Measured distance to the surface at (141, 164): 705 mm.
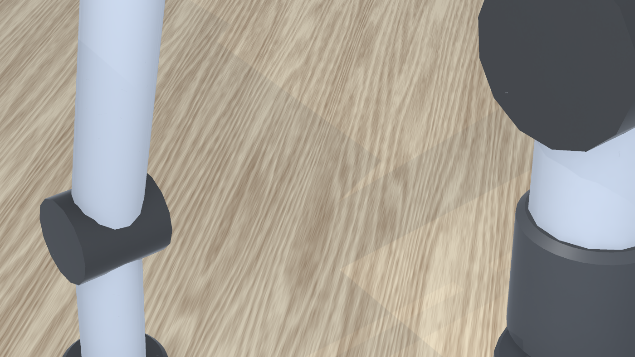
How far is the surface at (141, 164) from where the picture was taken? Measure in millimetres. 705 mm.
